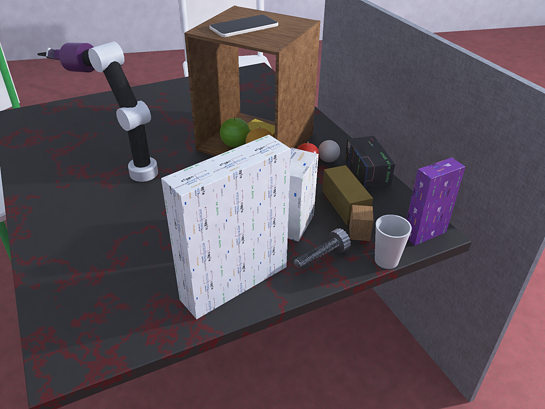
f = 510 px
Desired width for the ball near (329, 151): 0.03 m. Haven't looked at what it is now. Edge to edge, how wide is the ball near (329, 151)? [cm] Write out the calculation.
Distance ≈ 129.2 cm
Endpoints: (319, 151), (339, 151)
Size in pixels = 339 - 319 = 20 px
True size = distance × size in pixels / focal length = 129.2 × 20 / 510 = 5.1 cm
